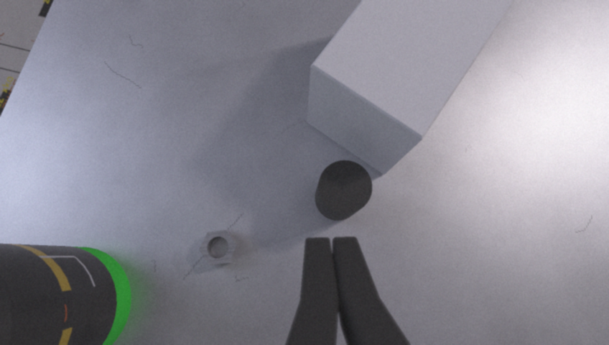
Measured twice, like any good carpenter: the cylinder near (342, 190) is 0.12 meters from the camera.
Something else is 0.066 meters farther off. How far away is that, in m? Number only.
0.186
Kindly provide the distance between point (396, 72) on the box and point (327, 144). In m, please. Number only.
0.05
